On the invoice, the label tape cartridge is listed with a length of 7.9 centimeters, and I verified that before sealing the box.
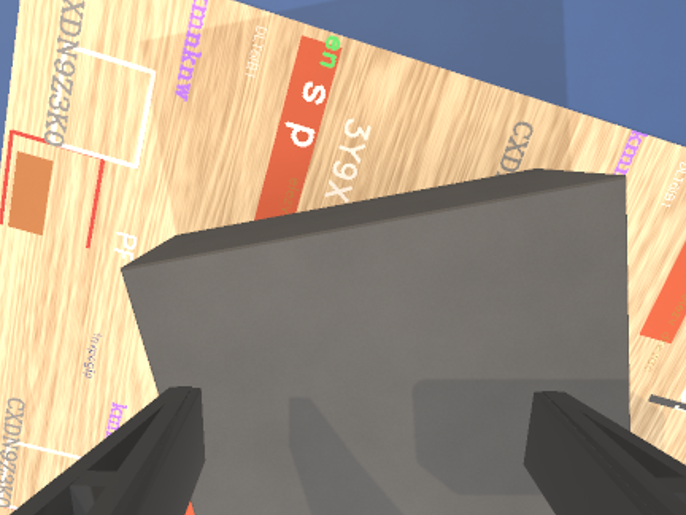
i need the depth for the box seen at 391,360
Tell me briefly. Roughly 14.5 centimeters from the viewpoint.
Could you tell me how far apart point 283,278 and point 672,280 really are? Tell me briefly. I'd say 17.7 centimeters.
